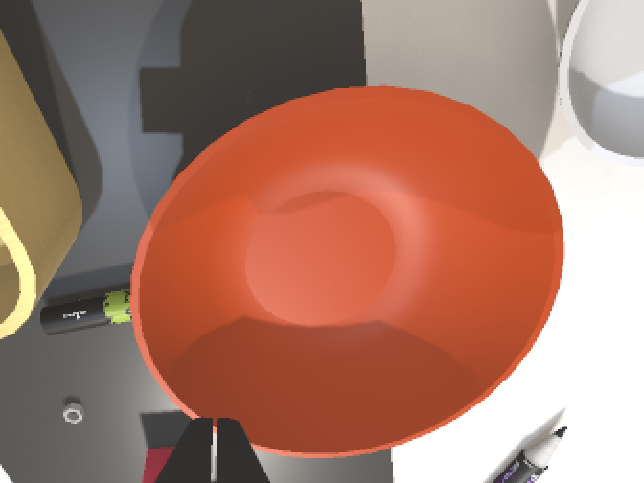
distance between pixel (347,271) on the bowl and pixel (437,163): 2.3 inches
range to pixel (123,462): 10.1 inches
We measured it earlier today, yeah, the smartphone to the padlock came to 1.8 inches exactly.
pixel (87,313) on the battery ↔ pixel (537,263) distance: 7.1 inches
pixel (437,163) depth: 7.8 inches
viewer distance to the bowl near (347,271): 9 inches
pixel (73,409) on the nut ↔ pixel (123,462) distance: 2 inches
